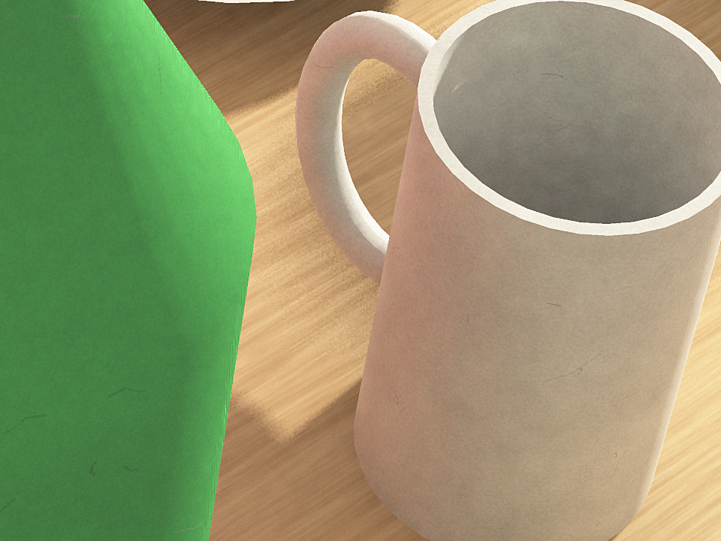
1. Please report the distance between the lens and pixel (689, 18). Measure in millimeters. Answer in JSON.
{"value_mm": 980}
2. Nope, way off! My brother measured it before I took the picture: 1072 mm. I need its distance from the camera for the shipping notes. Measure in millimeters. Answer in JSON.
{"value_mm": 1072}
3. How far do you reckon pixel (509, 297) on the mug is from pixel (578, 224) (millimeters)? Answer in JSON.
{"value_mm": 28}
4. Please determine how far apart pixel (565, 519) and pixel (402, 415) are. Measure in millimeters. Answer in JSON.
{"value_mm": 46}
